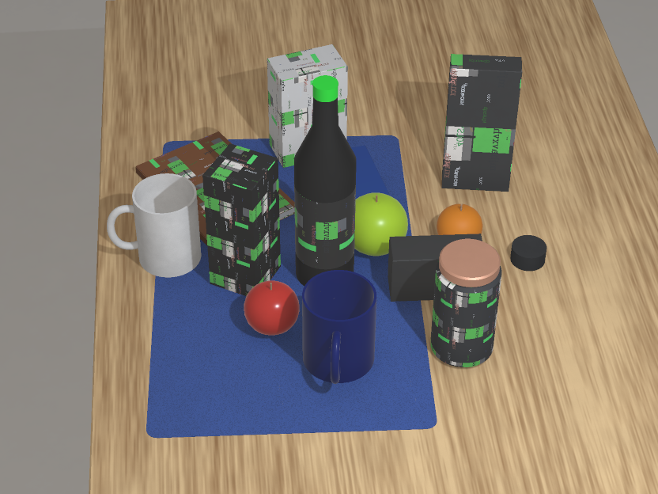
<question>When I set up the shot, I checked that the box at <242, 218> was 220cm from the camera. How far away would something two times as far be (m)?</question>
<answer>That would be 4.4 m.</answer>
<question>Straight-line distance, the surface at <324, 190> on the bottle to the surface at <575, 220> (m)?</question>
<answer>Straight line: 0.51 m.</answer>
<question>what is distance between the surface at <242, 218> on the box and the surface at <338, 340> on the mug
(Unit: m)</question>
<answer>It comes to 0.26 m.</answer>
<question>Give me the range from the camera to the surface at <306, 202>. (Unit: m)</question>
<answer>The camera is 2.2 m from the surface at <306, 202>.</answer>
